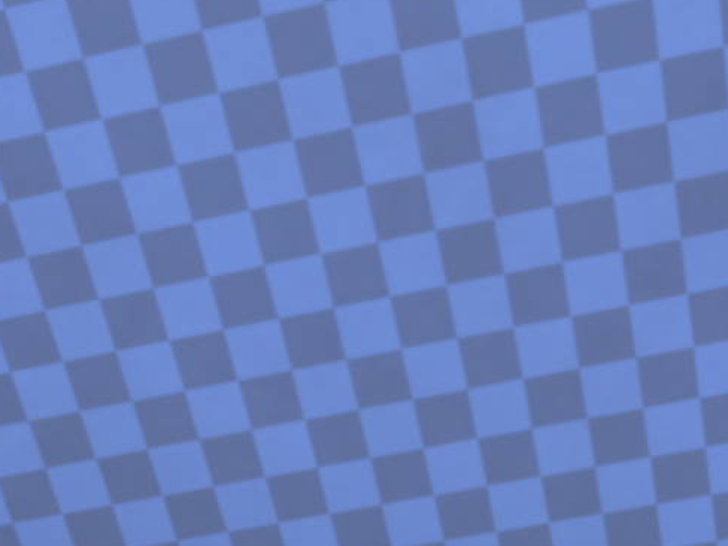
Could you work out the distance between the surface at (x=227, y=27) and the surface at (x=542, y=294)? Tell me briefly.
Just about 5.7 cm.

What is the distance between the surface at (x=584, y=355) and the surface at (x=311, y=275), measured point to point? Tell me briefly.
About 4.2 cm apart.

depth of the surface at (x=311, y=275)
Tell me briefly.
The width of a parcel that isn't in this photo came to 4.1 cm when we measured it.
It's about 11.7 cm away.

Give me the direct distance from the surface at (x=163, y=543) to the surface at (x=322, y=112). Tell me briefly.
The distance is about 7.3 cm.

